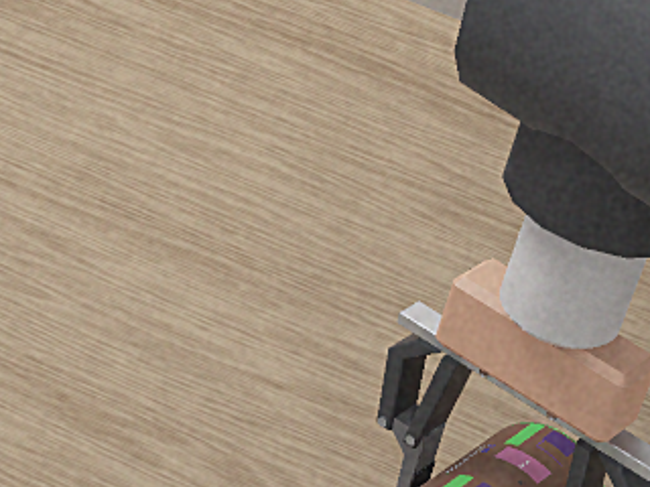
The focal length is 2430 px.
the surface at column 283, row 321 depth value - 2073 millimetres
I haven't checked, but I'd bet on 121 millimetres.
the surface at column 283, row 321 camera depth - 2073 millimetres
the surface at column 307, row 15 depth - 2275 millimetres
